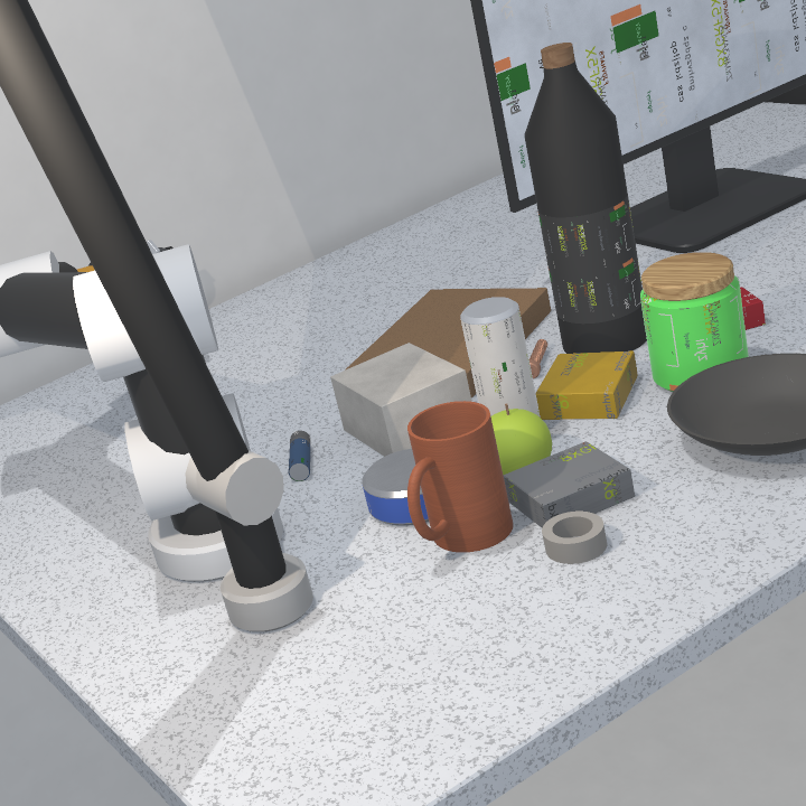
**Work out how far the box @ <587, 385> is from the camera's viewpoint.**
4.4 ft.

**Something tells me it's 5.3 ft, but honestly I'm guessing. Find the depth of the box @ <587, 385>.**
4.4 ft.

